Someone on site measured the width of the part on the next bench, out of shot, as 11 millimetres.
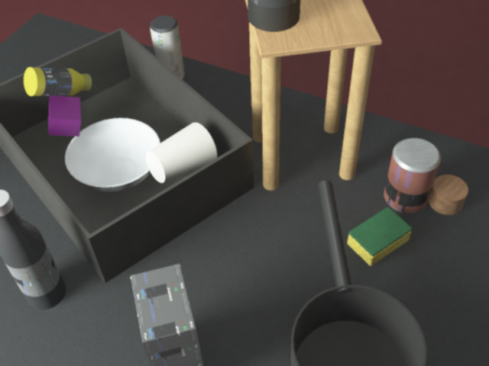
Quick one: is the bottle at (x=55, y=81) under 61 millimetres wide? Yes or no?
yes
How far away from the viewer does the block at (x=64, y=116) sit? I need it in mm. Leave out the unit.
1075
